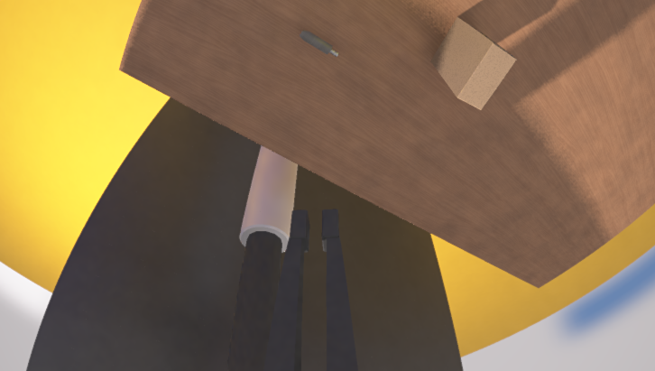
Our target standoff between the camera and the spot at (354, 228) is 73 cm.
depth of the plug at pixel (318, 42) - 30.9 cm
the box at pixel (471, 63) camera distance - 25.2 cm
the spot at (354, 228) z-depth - 101.4 cm
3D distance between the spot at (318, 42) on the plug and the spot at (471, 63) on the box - 15.8 cm
